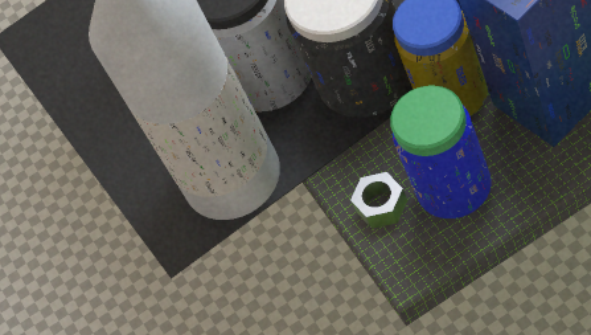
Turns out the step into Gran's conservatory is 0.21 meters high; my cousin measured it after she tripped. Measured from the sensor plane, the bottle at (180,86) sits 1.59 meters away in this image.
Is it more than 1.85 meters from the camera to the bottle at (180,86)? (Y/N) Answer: N
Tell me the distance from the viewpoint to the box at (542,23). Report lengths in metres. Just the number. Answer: 1.58
